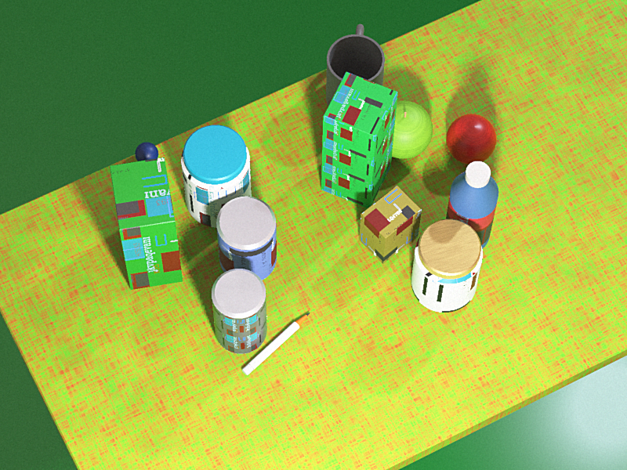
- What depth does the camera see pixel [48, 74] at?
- 11.9 ft
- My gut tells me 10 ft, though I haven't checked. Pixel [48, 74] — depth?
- 11.9 ft
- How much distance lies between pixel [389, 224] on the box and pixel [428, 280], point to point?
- 0.3 ft
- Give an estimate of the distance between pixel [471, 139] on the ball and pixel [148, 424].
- 1.8 ft
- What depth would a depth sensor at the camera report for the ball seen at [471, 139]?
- 8.1 ft
